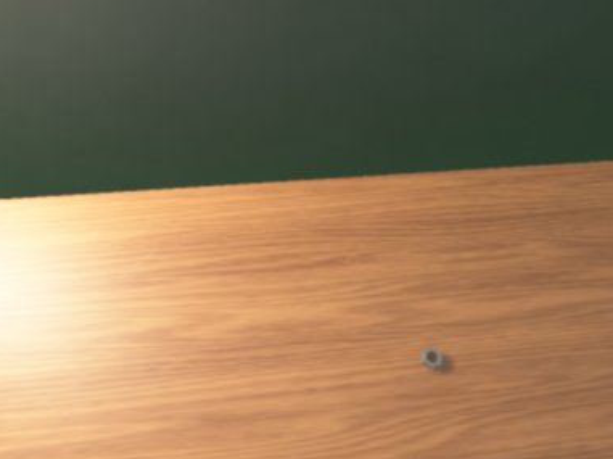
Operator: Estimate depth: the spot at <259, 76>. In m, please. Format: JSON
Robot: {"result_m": 0.598}
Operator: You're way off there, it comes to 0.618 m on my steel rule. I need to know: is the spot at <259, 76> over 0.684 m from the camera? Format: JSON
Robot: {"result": false}
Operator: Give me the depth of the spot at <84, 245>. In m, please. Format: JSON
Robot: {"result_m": 0.407}
